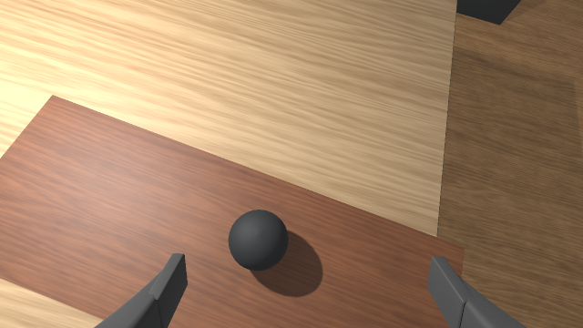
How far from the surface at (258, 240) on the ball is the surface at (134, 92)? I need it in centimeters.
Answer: 29
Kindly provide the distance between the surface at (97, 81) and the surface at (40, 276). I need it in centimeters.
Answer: 26.2
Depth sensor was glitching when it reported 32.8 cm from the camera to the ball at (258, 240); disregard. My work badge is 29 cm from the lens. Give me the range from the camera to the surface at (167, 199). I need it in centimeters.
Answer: 41.4
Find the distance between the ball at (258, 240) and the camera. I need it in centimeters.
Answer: 34
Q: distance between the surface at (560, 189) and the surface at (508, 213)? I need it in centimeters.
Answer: 25.1
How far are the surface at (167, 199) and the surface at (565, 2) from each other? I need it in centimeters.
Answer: 212.2
